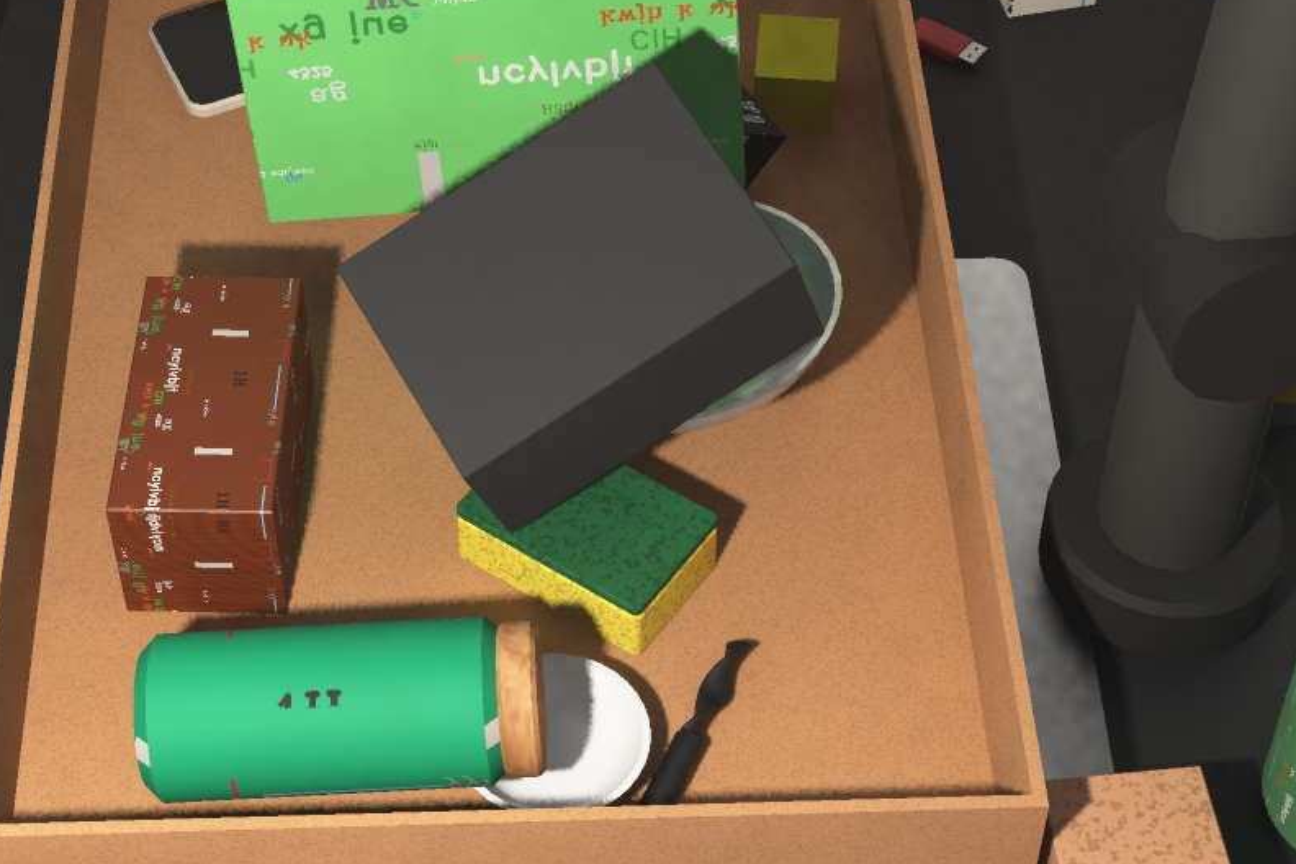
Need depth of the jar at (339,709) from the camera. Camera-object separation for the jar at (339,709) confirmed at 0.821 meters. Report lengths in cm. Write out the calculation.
Depth ≈ 82.1 cm (from the question)
Answer: 82.1 cm
